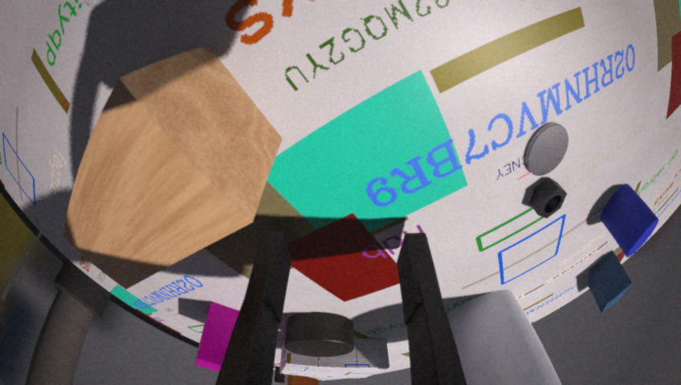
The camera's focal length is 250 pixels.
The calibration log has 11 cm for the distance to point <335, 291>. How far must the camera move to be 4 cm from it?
7 cm
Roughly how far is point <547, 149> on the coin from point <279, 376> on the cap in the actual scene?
31.4 cm
